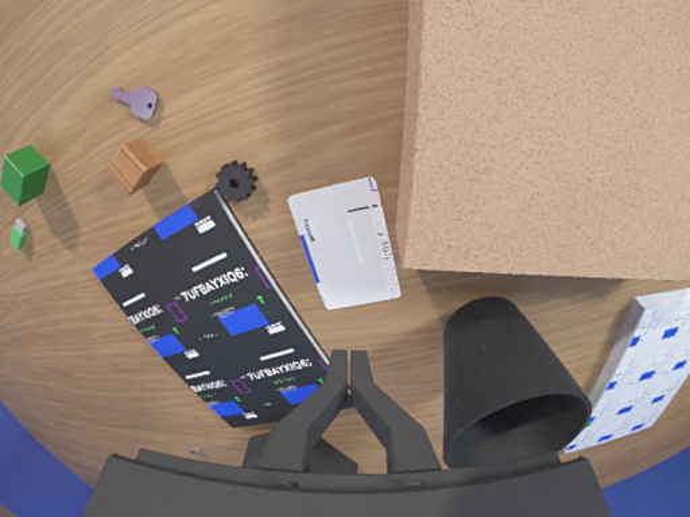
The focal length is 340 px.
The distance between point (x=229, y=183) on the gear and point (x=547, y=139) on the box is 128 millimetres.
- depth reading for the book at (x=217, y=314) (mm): 179
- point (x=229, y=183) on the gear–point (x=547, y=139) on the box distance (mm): 128
